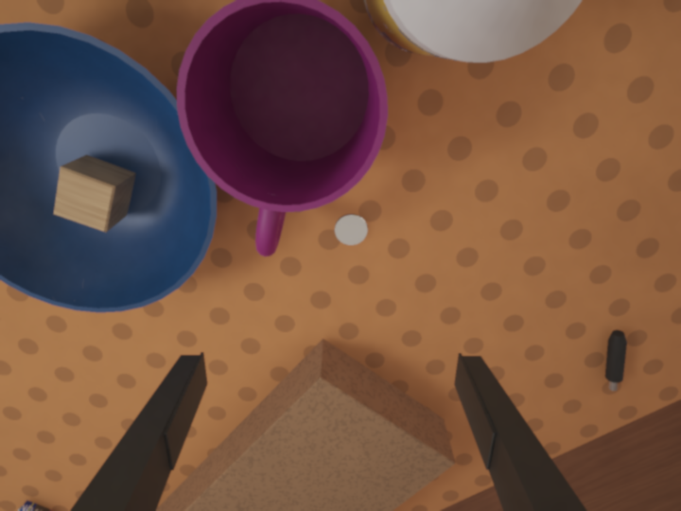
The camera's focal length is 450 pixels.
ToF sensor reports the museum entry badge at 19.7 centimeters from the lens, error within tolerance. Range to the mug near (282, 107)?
24.6 centimeters.
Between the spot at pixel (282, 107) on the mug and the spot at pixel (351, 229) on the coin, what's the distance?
8.3 centimeters.
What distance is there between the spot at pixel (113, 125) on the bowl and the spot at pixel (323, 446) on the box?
23.8 centimeters.
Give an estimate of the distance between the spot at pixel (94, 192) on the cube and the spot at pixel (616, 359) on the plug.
34.6 centimeters.
